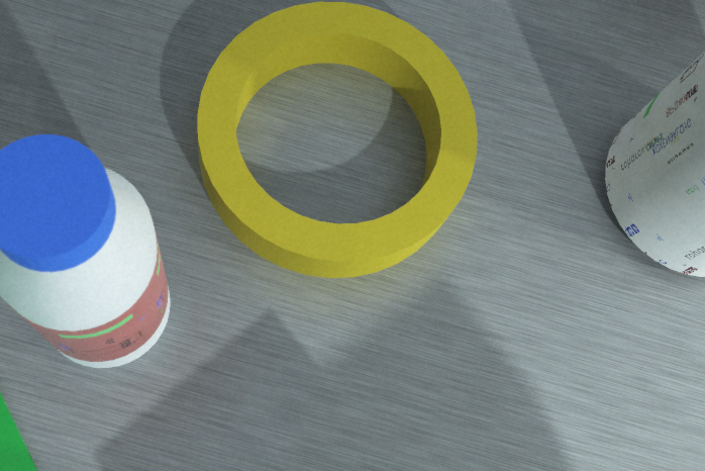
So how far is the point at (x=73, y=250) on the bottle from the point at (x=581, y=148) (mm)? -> 227mm.
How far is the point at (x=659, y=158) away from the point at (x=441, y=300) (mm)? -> 92mm.
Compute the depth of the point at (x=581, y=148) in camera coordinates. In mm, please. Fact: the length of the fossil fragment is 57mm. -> 355mm.
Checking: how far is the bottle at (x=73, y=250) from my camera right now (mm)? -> 194mm.
